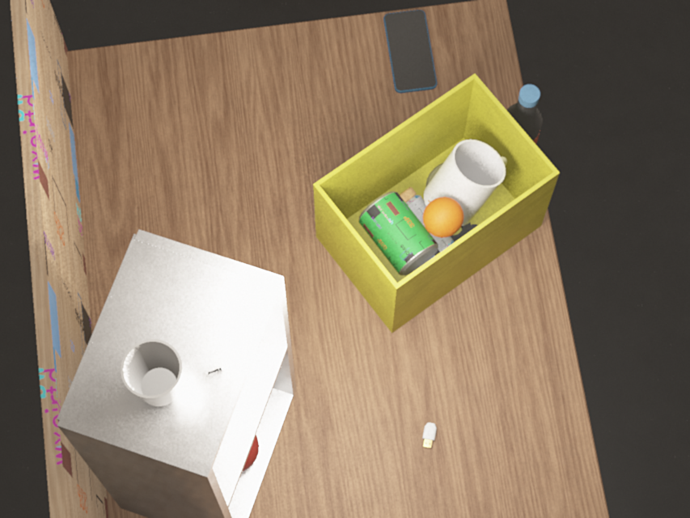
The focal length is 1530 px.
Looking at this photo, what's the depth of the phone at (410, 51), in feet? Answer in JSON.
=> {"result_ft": 8}
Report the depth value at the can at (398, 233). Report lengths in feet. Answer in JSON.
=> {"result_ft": 7}
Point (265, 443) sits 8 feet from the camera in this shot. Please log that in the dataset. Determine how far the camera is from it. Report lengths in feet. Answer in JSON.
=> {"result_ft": 8}
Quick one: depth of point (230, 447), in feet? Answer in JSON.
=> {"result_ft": 7}
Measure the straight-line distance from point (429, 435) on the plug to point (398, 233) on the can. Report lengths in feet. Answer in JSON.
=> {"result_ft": 1}
